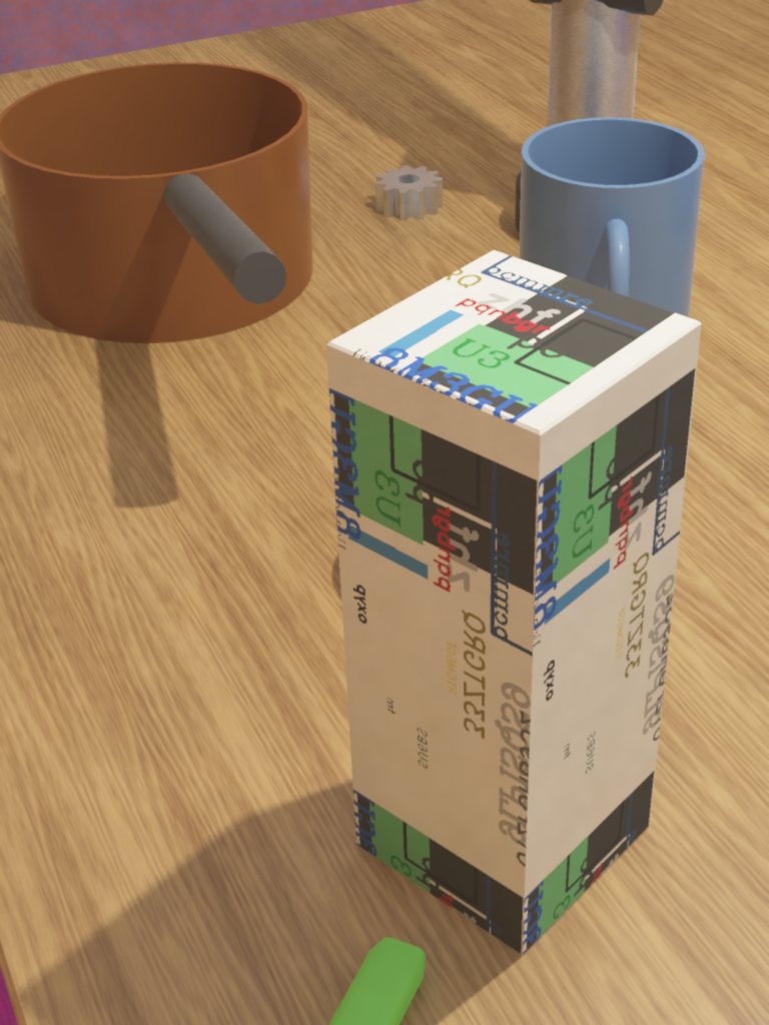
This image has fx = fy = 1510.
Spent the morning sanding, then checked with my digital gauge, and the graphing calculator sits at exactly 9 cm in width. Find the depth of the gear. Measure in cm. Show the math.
True size ~ 4.1 cm
Edge pixels: (375, 193), (442, 193)
Apparent size = 442 - 375 = 67 px
Distance = focal length * true size / apparent size = 1510 * 4.1 / 67 = 92.4 cm
